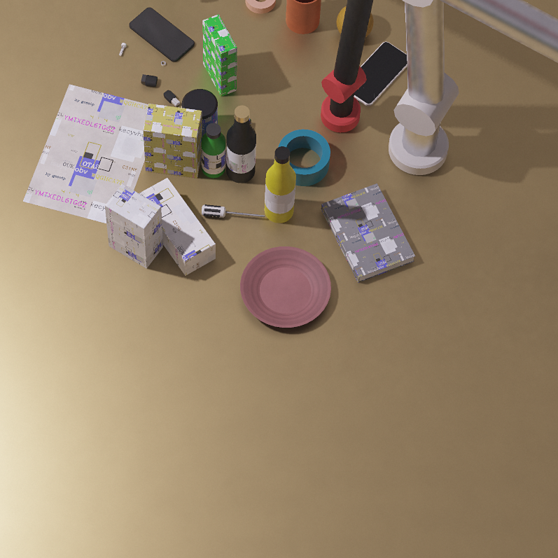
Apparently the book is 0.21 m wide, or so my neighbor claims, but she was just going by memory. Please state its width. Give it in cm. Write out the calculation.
Depth ~ 395.2 cm
Edge pixels: (340, 247), (395, 218)
Size in the image = sqrt((395 - 340)**2 + (247 - 218)**2) = 62 px
Focal length ~ 1950 px
Real size = depth * size in the image / focal length = 395.2 * 62 / 1950 = 12.6 cm
